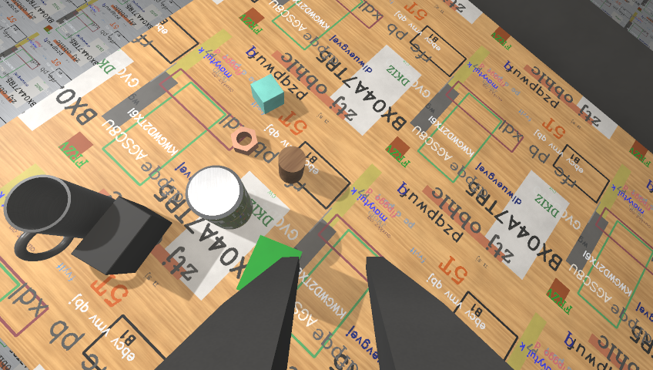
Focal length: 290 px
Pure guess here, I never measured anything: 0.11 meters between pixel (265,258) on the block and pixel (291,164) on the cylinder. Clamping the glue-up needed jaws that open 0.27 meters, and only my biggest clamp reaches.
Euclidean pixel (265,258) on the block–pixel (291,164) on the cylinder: 0.14 meters
